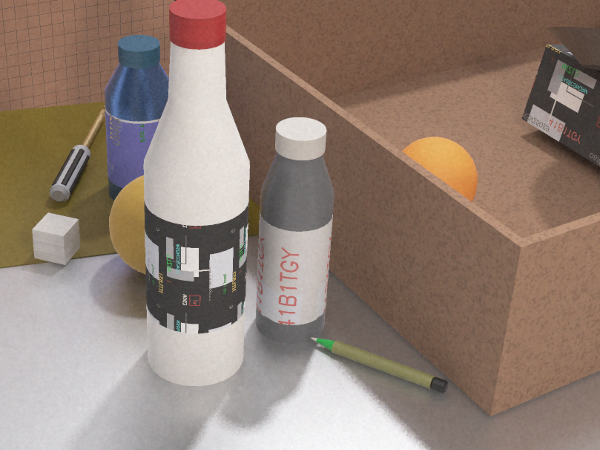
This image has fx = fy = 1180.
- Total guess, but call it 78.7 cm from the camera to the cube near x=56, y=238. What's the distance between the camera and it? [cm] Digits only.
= 80.5
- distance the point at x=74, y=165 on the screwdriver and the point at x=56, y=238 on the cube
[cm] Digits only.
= 11
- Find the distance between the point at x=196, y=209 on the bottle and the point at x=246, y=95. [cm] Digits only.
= 23.5
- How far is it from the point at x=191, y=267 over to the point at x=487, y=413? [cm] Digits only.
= 19.8
